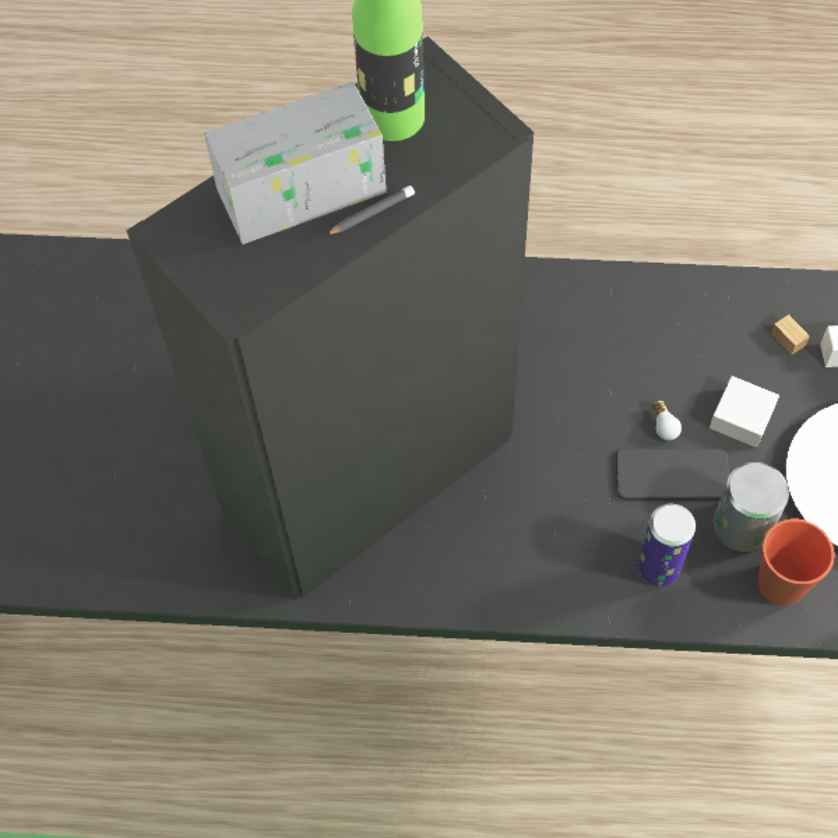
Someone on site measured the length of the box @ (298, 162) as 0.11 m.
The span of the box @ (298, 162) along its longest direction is 0.11 m.
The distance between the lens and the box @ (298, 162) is 0.94 m.
